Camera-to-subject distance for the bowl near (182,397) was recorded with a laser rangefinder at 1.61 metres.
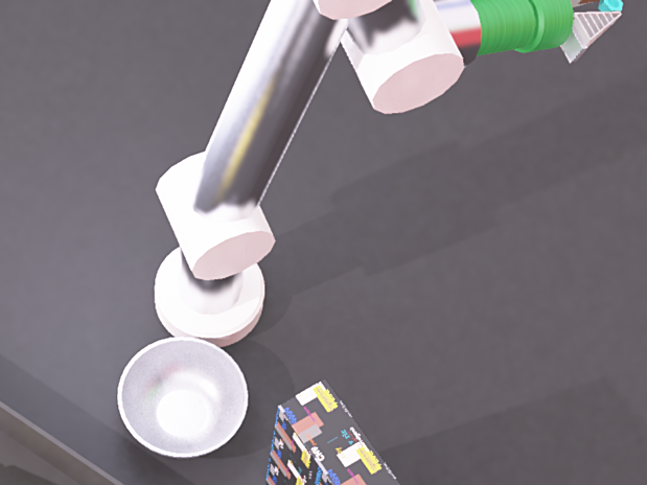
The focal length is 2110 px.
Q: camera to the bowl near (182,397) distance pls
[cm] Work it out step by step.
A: Depth ≈ 161.0 cm (from the question)
There's nothing to calculate: the depth is 161.0 cm.
